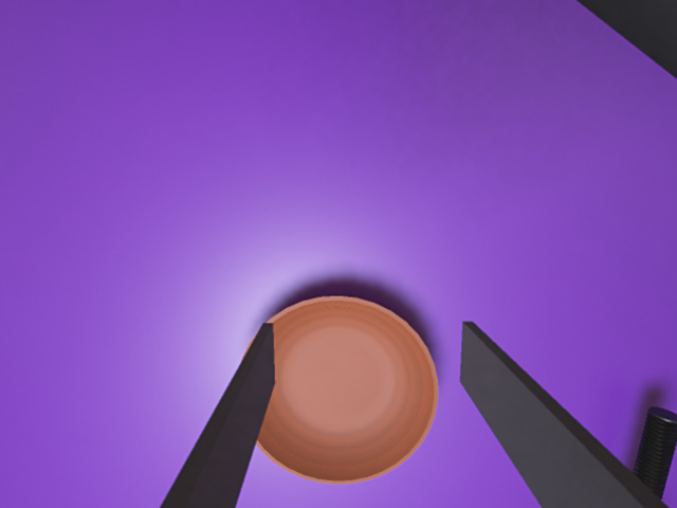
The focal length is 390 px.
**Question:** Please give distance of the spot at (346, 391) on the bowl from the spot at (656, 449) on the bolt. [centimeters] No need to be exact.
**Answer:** 22 centimeters

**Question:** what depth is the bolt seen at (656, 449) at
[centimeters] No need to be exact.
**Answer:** 28 centimeters

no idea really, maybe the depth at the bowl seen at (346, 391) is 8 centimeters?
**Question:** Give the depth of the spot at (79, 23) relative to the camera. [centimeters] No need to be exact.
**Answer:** 27 centimeters

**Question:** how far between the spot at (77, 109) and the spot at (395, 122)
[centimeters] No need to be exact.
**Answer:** 23 centimeters

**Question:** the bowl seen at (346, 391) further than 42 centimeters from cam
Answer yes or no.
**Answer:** no

